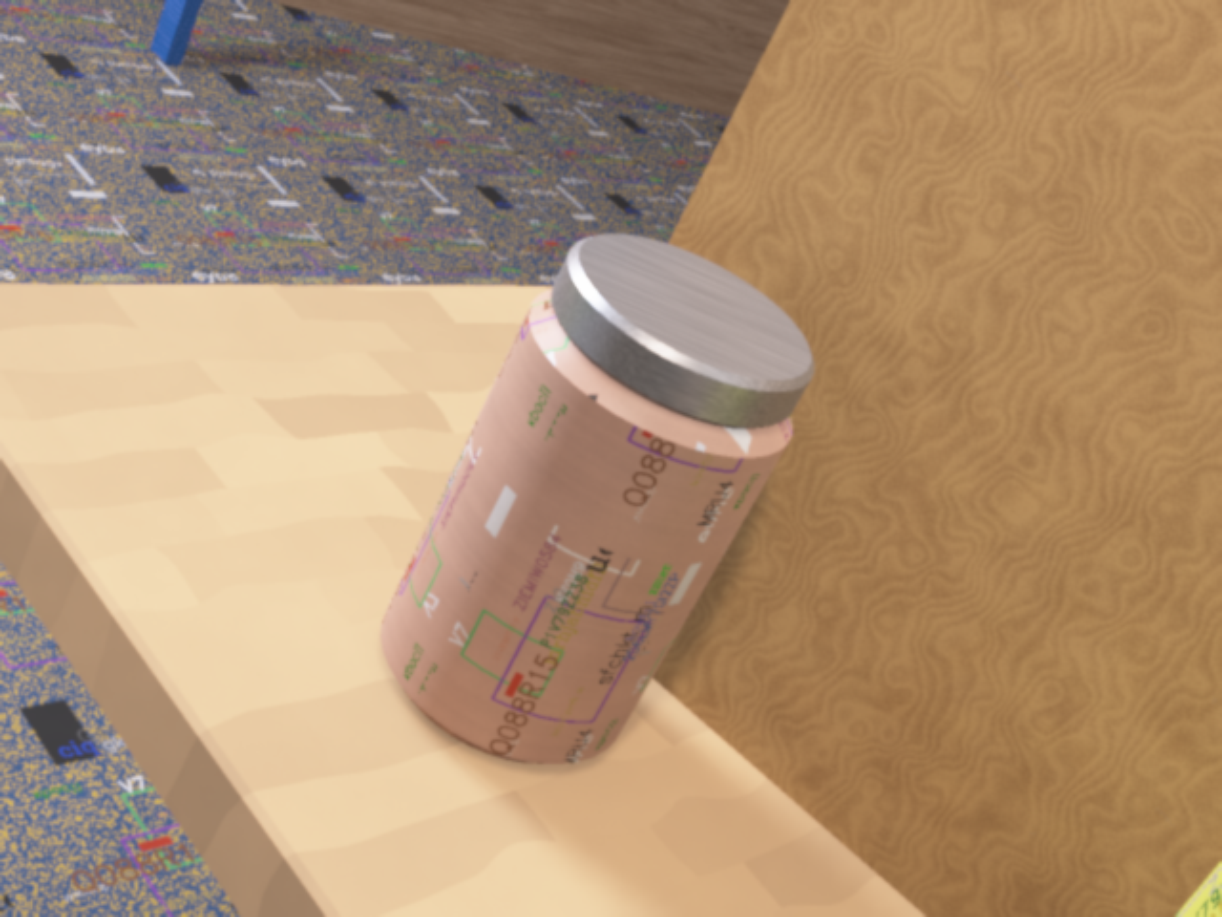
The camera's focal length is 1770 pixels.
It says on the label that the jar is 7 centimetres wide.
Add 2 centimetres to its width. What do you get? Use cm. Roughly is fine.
9 centimetres

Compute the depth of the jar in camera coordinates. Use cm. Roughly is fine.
Approximately 42 centimetres

